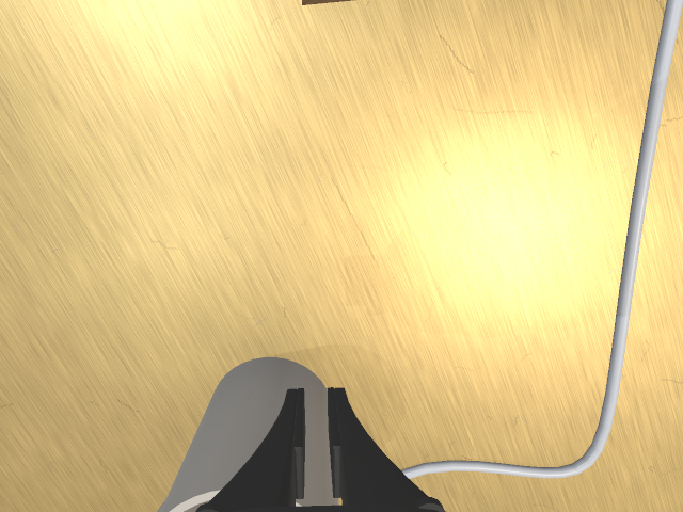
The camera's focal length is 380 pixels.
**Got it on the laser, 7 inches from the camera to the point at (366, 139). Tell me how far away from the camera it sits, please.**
7 inches

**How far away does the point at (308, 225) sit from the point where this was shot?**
7.3 inches

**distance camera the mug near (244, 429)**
5.7 inches

